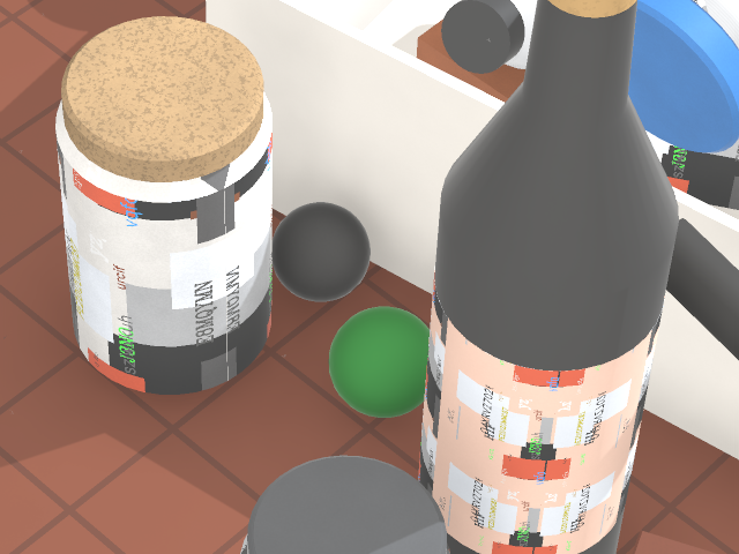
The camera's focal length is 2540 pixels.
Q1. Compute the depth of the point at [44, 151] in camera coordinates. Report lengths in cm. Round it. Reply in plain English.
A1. I'd say 107 cm.

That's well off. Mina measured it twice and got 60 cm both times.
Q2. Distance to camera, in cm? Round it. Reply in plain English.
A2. The depth is 60 cm.

